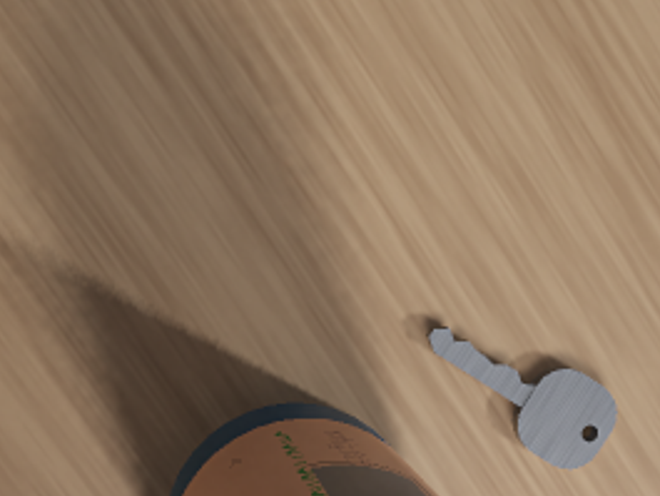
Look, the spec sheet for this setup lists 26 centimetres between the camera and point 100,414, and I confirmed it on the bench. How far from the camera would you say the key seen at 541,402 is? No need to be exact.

28 centimetres

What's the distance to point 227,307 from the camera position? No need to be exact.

26 centimetres

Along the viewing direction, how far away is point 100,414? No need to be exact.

26 centimetres

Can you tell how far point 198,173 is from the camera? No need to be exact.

26 centimetres

